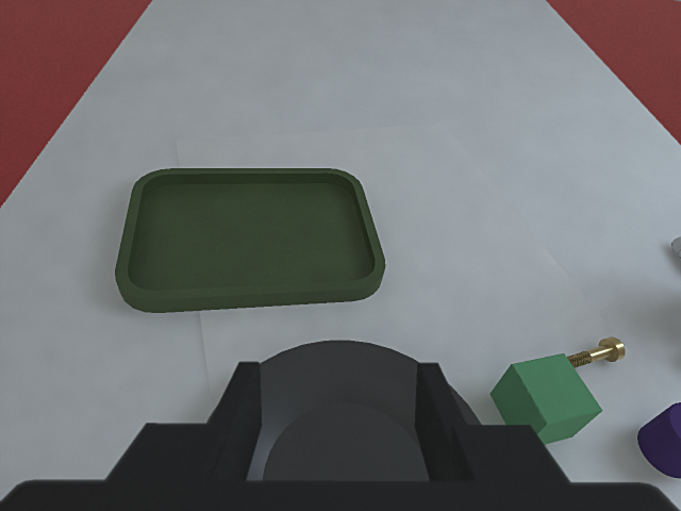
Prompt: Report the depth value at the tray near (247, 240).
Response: 341mm.

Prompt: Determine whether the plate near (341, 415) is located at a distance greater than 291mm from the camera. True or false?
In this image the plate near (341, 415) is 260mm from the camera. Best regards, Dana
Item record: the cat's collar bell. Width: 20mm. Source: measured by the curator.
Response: False.

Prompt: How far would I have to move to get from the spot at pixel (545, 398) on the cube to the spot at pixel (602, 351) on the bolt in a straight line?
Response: 84mm.

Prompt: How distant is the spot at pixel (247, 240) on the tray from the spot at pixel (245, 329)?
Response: 77mm.

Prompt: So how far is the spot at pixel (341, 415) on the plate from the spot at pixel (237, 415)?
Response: 158mm.

